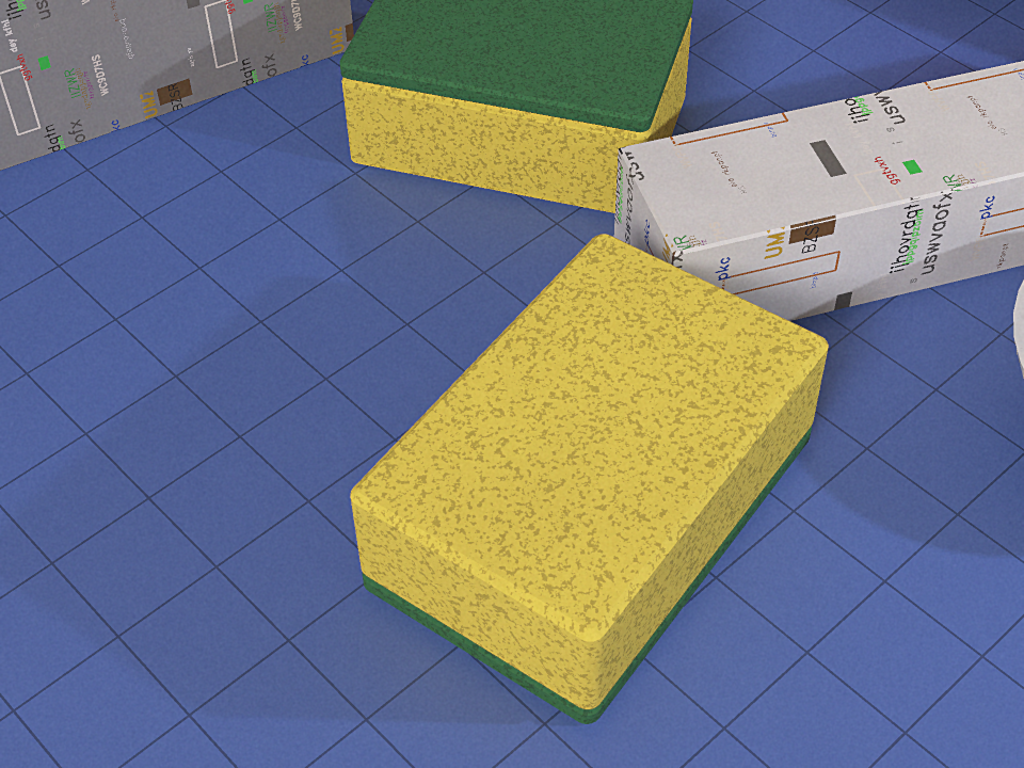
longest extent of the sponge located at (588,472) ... 0.112 metres
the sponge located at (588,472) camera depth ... 0.377 metres
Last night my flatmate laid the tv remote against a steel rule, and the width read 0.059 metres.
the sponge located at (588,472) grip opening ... 0.077 metres
